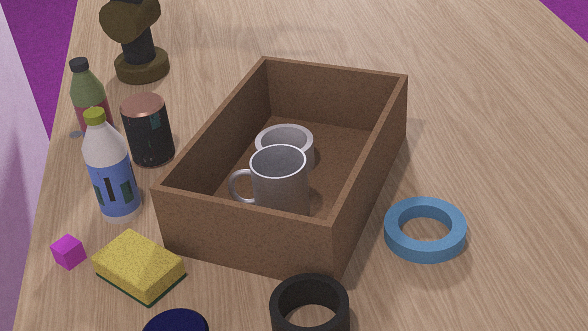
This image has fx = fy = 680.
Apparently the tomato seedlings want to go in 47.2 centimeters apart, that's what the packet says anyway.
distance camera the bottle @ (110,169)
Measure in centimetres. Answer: 98 centimeters.
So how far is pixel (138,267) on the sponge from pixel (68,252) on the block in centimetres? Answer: 11.8 centimeters.
